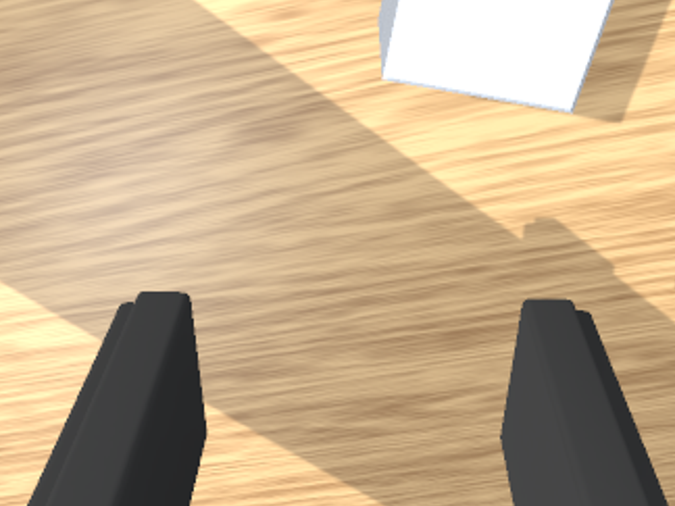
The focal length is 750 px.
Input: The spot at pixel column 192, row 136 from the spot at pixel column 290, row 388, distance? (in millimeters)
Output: Approximately 85 millimeters
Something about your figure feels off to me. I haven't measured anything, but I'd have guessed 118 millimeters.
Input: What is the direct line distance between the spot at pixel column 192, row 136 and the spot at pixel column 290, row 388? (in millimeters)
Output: Approximately 85 millimeters
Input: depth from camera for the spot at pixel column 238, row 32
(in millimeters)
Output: Approximately 164 millimeters
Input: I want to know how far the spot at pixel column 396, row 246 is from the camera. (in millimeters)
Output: Approximately 196 millimeters
